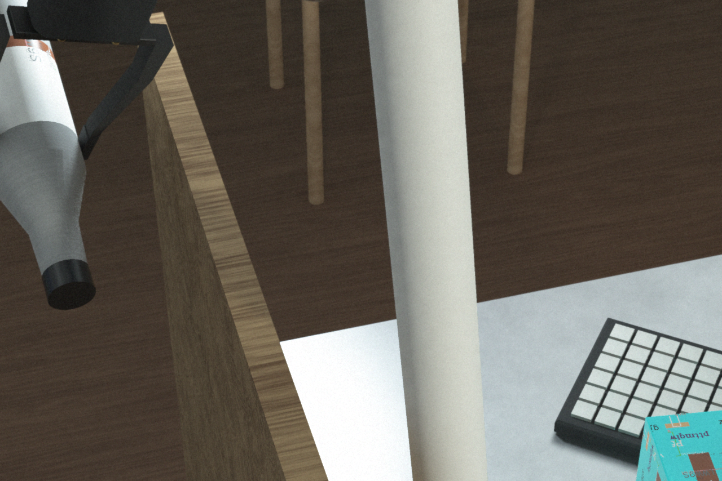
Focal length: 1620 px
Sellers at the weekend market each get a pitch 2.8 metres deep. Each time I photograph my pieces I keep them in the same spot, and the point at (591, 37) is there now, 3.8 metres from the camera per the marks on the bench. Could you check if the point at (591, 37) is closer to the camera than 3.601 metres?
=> Nope
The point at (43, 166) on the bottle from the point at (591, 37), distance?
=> It comes to 2.8 metres.
